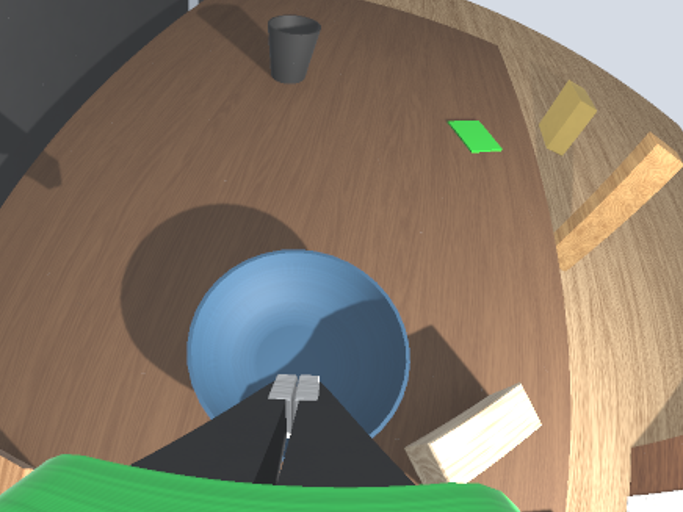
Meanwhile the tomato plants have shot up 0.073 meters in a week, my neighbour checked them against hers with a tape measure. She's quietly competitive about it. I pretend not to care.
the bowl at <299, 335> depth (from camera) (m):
0.295
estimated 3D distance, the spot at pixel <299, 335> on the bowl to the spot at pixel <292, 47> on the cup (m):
0.358
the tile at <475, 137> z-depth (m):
0.499
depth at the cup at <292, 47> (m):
0.427
